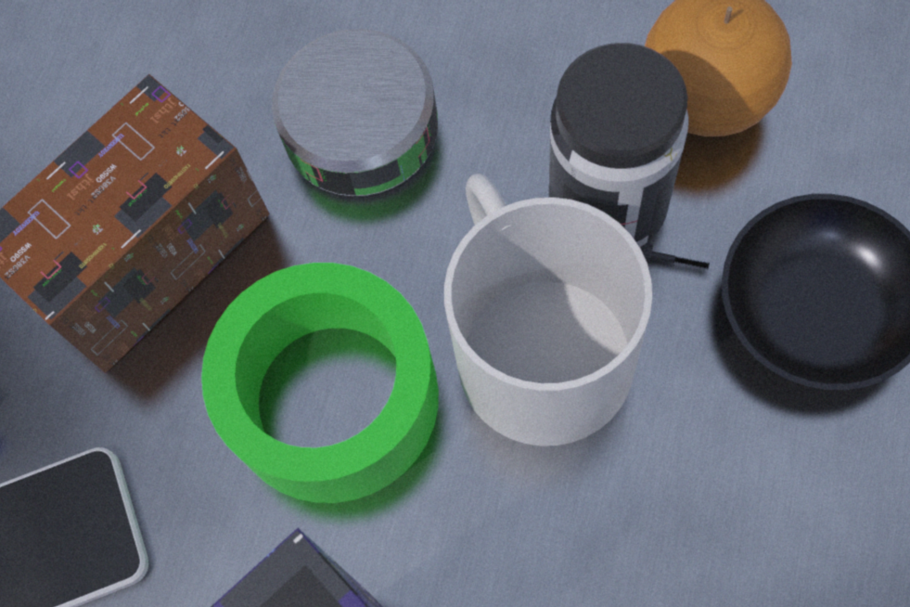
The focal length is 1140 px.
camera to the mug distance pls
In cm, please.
58 cm

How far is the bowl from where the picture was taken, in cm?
57.5 cm

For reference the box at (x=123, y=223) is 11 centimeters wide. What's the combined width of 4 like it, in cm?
44 cm

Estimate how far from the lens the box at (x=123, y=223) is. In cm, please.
49.4 cm

